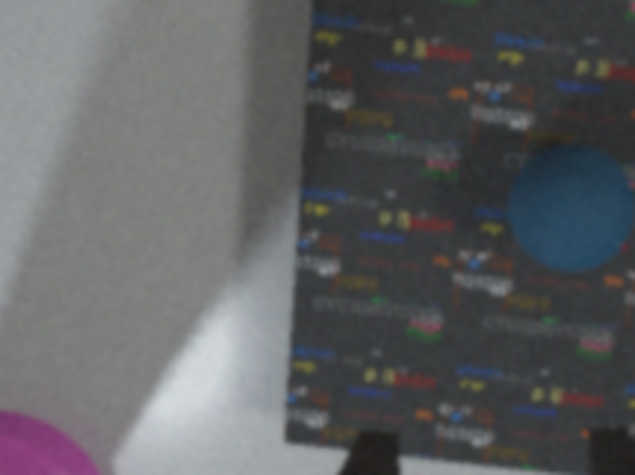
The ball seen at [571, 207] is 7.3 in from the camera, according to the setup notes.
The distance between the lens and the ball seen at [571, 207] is 7.3 in.
